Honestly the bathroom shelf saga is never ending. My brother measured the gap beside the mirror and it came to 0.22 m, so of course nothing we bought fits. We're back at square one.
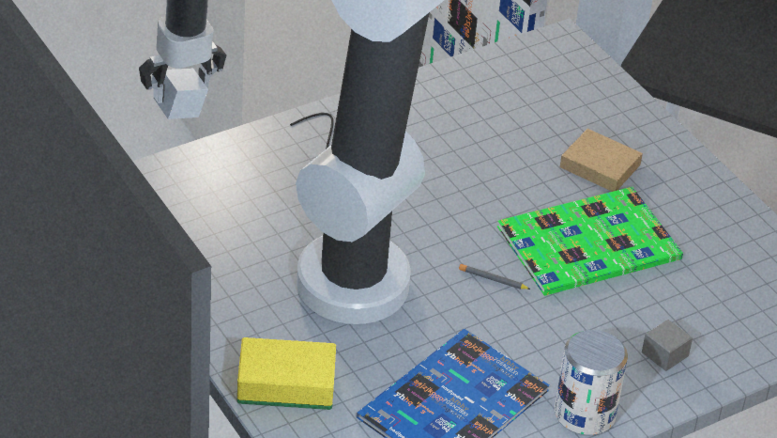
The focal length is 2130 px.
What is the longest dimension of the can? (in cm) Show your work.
Depth ~ 251.0 cm
Edge pixels: (581, 433), (600, 331)
Apparent size = sqrt((600 - 581)**2 + (433 - 331)**2) = 104 px
Actual size = depth * apparent size / focal length = 251.0 * 104 / 2130 = 12.3 cm
